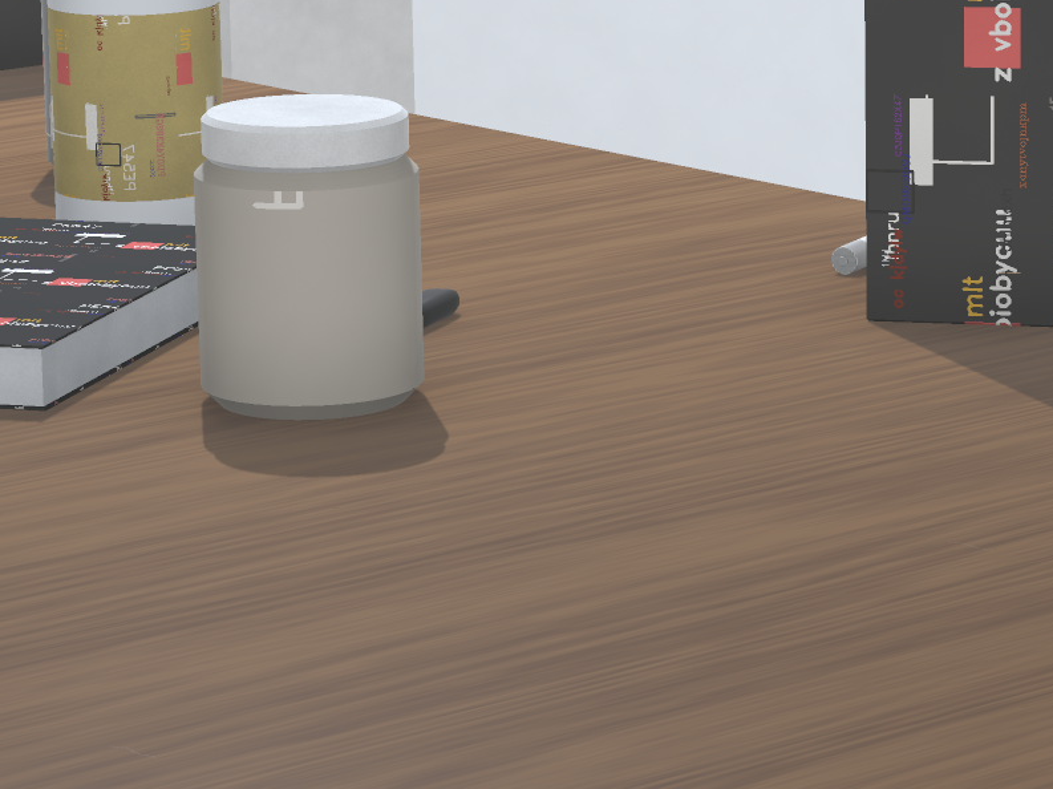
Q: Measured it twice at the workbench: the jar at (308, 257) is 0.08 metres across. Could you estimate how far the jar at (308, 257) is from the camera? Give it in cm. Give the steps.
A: Actual size ≈ 8.0 cm (from the question)
Endpoints: (197, 259), (420, 254)
Size in pixels = sqrt((420 - 197)^2 + (259 - 254)^2) = 223 px
Focal length ≈ 5080 px
Depth = focal length * actual size / size in pixels = 5080 * 8.0 / 223 = 182.2 cm
